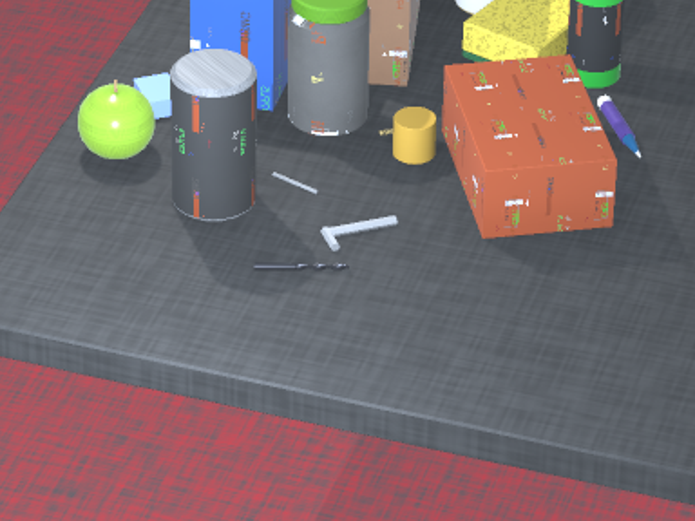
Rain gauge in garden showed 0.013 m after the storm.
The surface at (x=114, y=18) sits 4.4 m from the camera.
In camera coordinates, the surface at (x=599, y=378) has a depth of 2.7 m.
